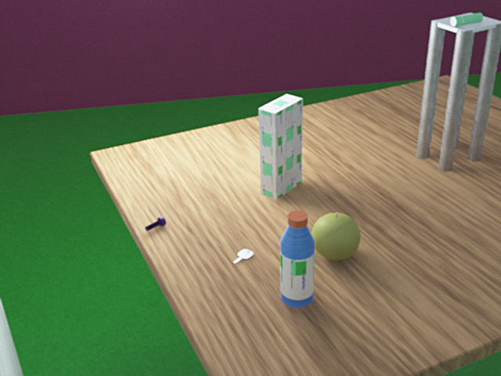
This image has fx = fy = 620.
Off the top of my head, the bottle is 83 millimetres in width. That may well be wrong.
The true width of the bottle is 51 millimetres.
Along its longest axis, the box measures 200 millimetres.
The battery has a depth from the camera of 1224 millimetres.
